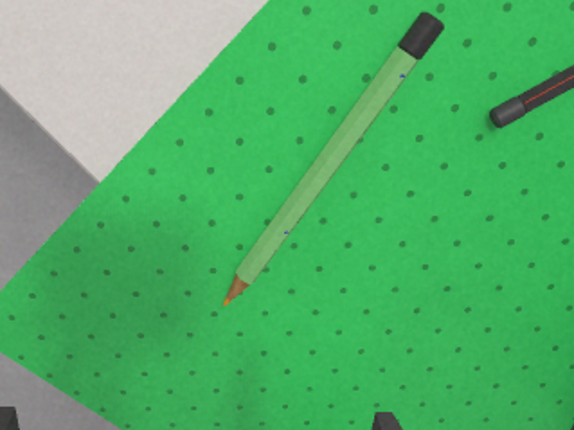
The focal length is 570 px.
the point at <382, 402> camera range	29 centimeters
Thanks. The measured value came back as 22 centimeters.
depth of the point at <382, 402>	22 centimeters
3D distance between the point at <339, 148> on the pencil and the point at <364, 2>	4 centimeters
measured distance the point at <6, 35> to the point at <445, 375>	19 centimeters
